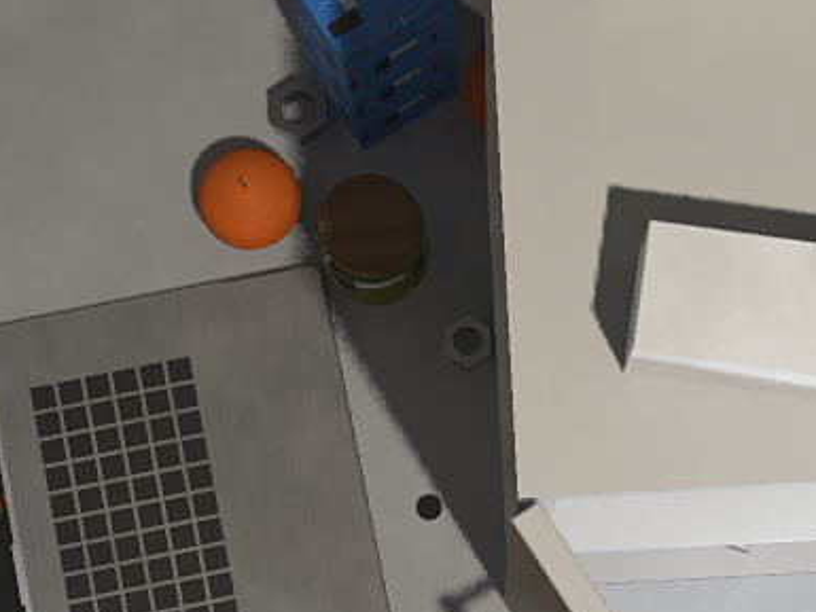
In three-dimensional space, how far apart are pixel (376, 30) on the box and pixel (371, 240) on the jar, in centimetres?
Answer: 15 centimeters
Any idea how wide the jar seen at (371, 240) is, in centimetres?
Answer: 7 centimeters
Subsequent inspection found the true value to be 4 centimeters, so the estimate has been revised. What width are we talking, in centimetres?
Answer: 4 centimeters
